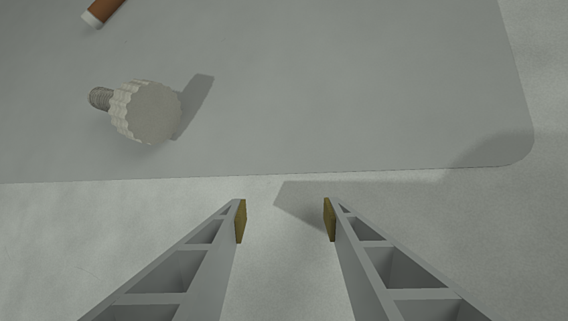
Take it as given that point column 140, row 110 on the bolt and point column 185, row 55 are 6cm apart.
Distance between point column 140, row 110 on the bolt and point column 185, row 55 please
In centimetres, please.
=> 6
